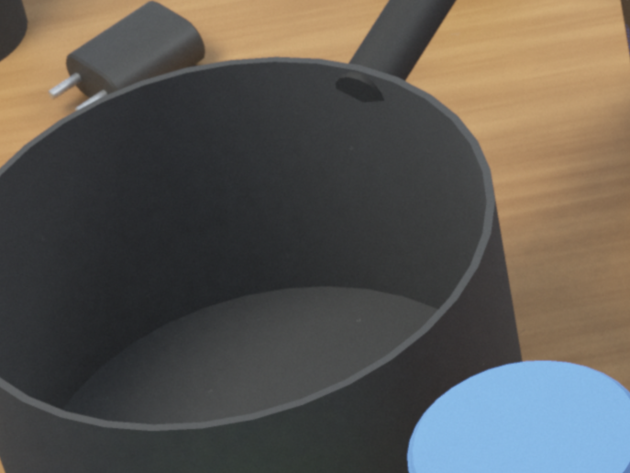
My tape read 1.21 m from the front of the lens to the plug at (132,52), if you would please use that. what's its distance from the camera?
1.21 m
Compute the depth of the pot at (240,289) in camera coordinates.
1.13 m
